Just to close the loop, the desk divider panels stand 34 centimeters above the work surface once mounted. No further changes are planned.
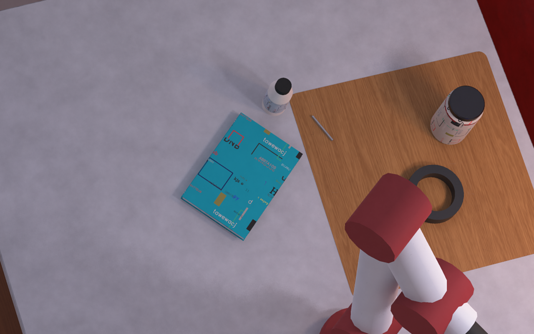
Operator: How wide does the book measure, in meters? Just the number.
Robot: 0.14
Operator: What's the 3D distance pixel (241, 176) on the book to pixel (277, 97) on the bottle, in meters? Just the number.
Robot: 0.16
